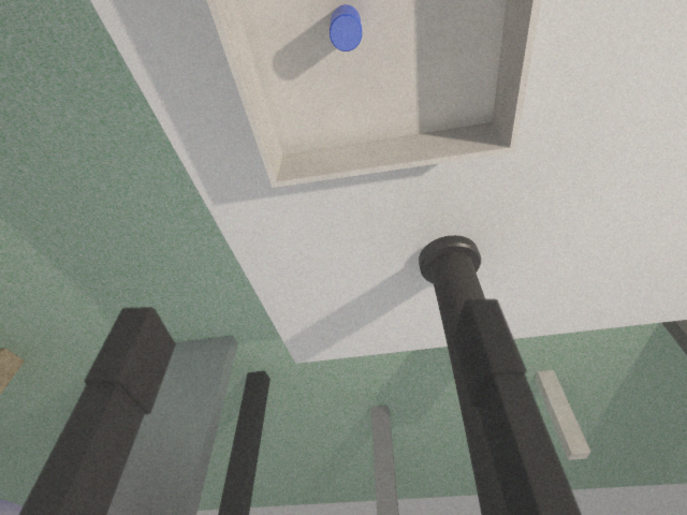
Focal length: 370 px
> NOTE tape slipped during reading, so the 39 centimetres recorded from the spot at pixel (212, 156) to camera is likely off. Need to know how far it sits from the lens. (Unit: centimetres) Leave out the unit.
44.5
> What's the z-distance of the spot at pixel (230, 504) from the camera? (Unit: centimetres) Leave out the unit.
160.9
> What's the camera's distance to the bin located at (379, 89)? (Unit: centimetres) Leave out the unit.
38.8
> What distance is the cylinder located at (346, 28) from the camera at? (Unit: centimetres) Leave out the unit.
31.2
